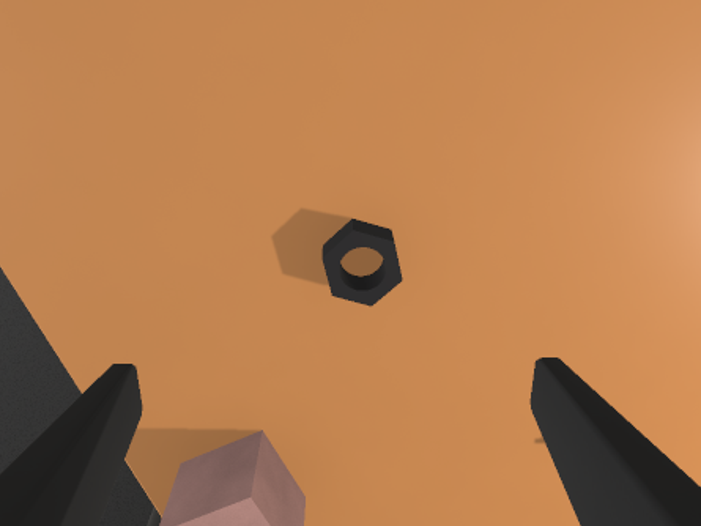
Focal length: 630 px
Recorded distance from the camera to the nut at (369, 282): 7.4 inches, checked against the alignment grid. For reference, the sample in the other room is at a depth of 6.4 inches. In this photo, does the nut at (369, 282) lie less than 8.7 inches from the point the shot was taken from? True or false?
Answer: True
